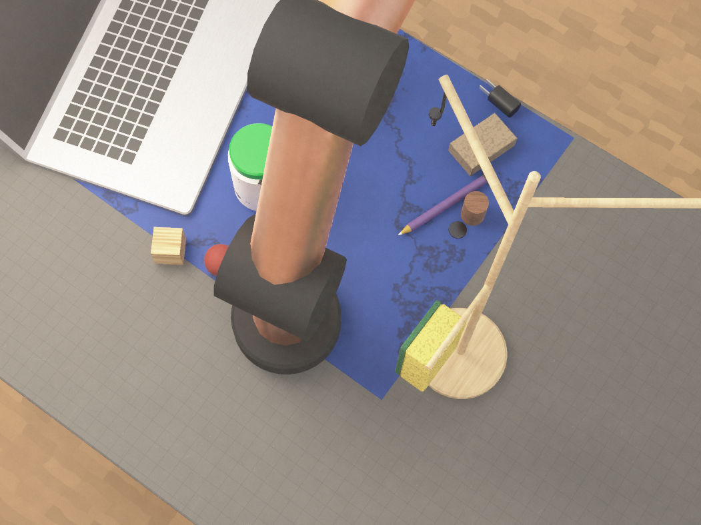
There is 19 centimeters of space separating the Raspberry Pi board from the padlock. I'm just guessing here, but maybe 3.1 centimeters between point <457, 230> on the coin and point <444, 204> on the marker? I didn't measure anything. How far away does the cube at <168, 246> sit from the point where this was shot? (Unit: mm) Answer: 1303
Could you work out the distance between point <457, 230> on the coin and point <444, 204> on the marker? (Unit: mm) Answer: 36
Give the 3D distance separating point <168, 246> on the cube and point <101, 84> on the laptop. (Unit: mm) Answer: 260
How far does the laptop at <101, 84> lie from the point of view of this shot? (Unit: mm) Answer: 1404
